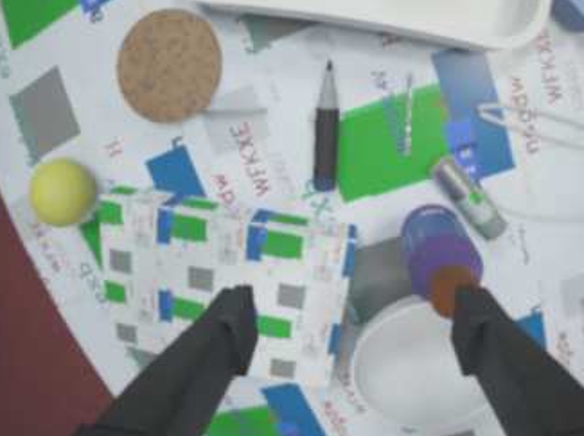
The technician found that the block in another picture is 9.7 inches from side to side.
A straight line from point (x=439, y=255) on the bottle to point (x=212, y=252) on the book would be 6.3 inches long.
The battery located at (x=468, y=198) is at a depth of 11.3 inches.
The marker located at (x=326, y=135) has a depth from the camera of 11.5 inches.
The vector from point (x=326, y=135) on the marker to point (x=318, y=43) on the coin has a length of 2.6 inches.
